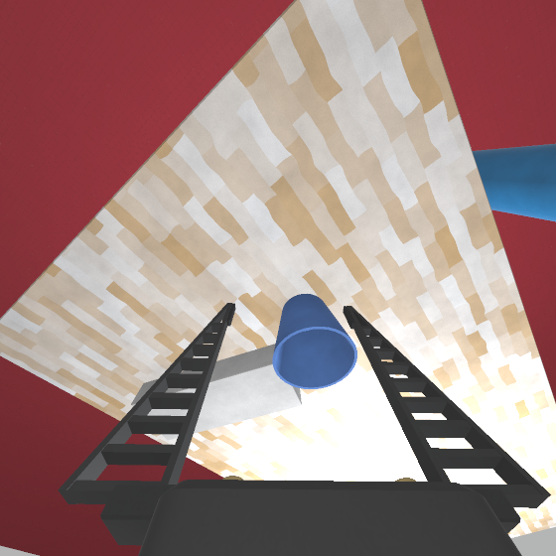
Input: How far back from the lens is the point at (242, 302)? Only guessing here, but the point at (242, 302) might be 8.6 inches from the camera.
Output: 11.6 inches
